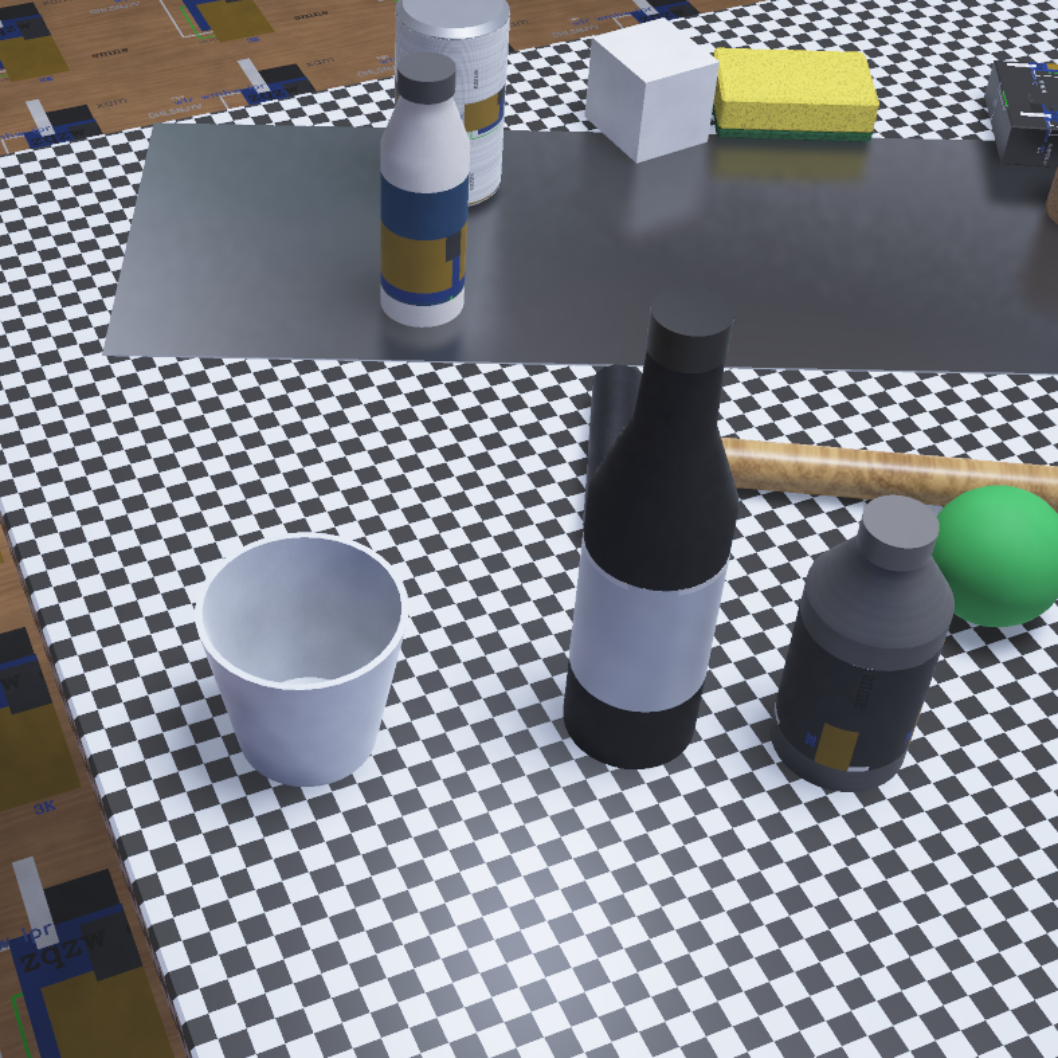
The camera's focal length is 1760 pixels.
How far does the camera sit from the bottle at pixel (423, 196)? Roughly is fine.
93 cm

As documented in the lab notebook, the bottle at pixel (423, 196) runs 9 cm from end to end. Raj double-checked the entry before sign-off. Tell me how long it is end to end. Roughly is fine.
9 cm

